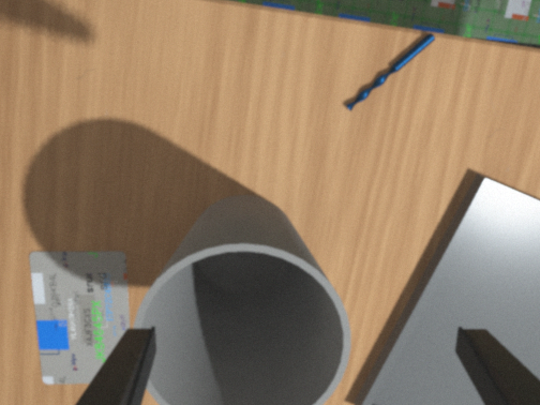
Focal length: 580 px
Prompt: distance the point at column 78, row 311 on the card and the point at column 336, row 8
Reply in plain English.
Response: Close to 93.6 cm.

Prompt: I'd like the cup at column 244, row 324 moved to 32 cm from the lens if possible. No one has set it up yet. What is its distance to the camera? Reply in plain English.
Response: Approximately 31.2 cm.

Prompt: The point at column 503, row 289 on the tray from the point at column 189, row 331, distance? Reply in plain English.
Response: About 18.6 cm apart.

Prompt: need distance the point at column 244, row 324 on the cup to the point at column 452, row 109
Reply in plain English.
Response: The distance is about 16 cm.

